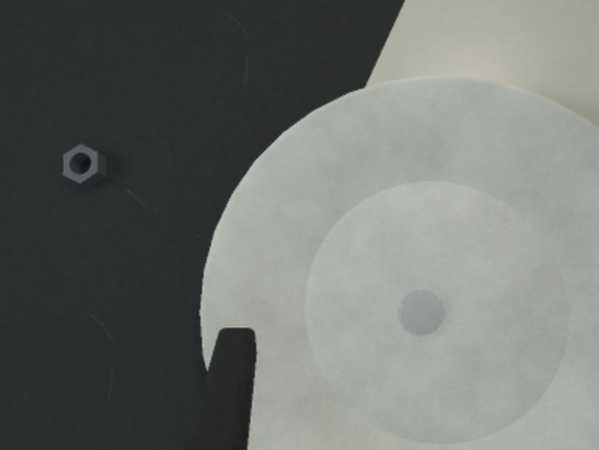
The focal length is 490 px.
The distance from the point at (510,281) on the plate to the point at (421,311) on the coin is 47mm.
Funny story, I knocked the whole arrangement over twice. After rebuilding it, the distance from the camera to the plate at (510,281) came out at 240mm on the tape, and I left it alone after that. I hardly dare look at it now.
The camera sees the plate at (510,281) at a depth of 240mm.
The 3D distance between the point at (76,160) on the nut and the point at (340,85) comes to 151mm.
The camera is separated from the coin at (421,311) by 239mm.
